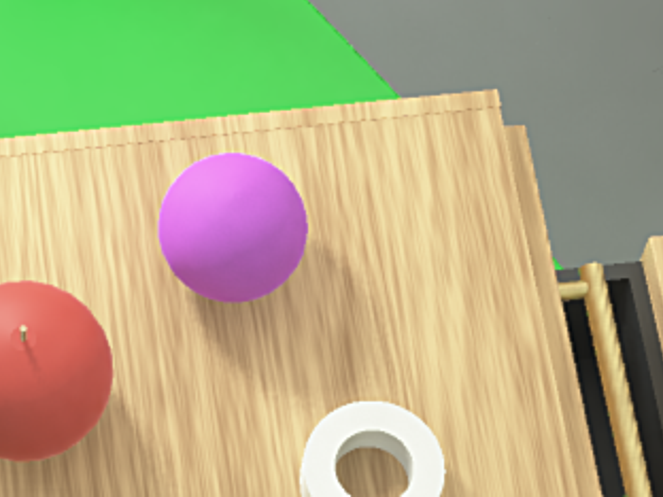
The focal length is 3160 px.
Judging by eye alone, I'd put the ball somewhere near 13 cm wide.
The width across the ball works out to 6 cm.
